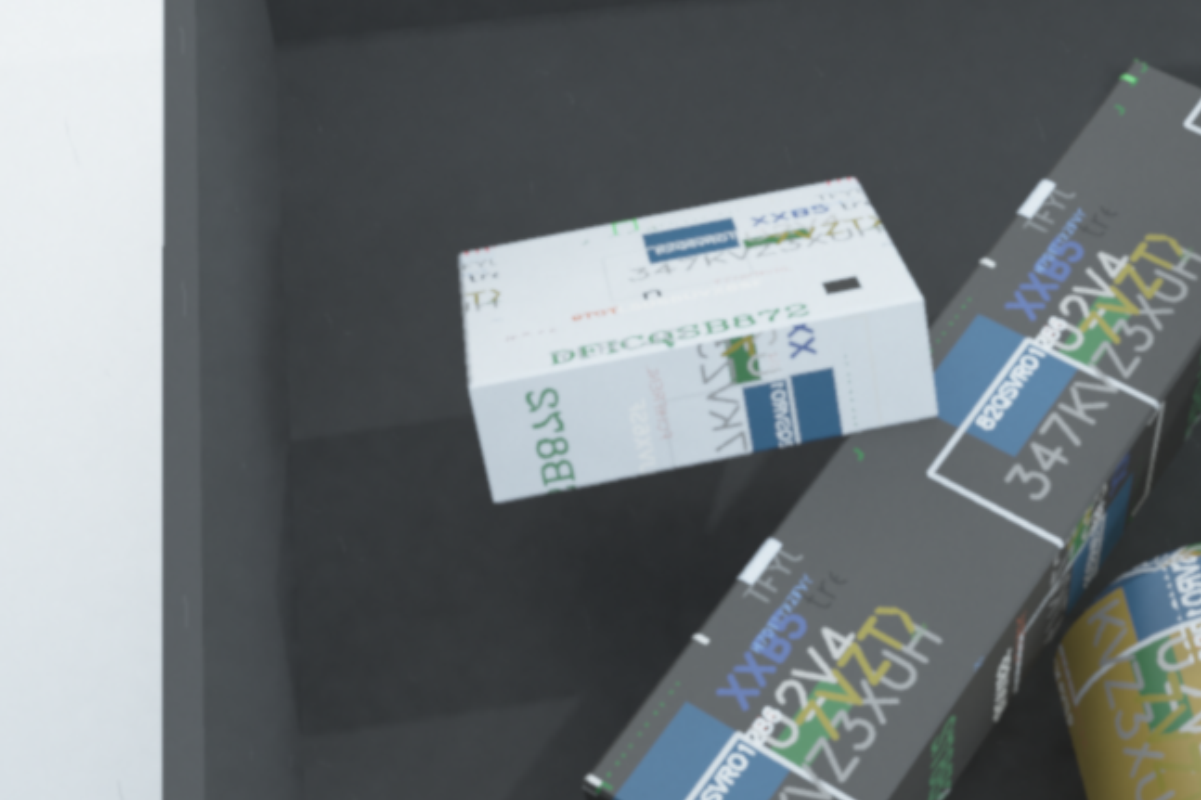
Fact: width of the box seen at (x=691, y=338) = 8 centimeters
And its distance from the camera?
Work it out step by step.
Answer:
True size = 8.0 cm (given)
Endpoints: (467, 380), (917, 293)
Size in the image = sqrt((917 - 467)**2 + (380 - 293)**2) = 458 px
Focal length ~ 2340 px
Depth = focal length * true size / size in the image = 2340 * 8.0 / 458 = 40.9 cm
